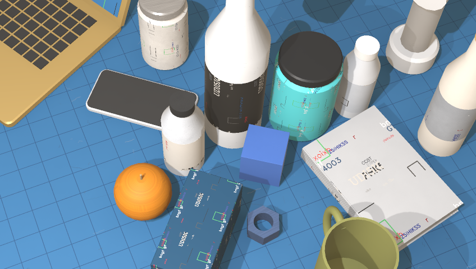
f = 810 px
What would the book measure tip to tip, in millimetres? 178 mm
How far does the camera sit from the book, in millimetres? 1024 mm
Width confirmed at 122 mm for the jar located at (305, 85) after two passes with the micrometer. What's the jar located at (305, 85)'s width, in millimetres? 122 mm
